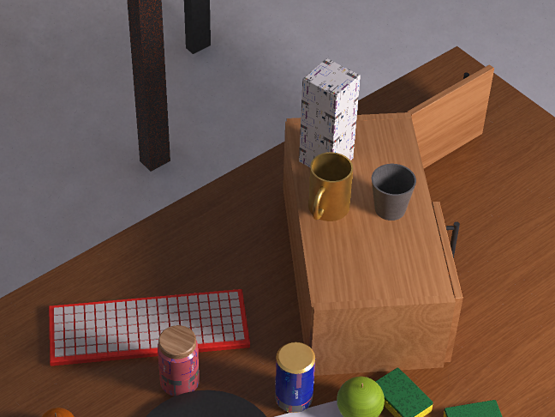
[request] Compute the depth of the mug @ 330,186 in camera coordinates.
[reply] Around 7.5 ft
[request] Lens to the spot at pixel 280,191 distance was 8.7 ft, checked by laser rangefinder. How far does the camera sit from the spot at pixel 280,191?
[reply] 8.7 ft
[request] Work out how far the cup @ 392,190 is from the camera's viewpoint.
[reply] Around 7.8 ft
